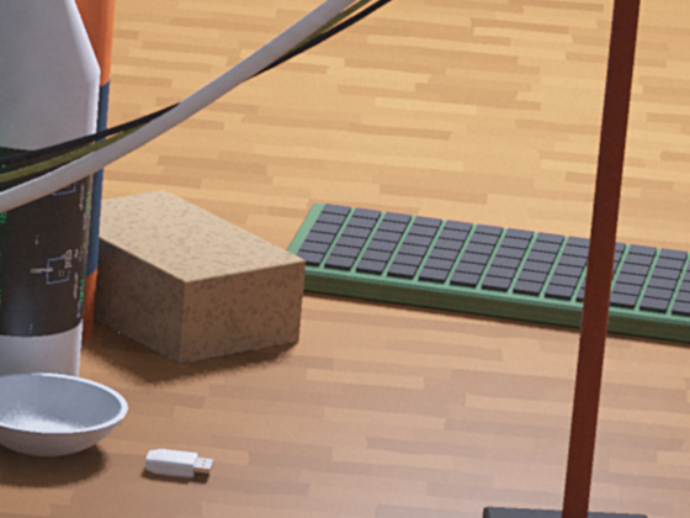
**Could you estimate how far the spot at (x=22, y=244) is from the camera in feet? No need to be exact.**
approximately 10 ft

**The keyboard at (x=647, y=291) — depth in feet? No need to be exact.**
approximately 11 ft

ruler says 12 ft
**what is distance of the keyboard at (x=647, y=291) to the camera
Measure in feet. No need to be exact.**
12 ft

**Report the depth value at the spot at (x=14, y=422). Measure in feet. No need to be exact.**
approximately 11 ft

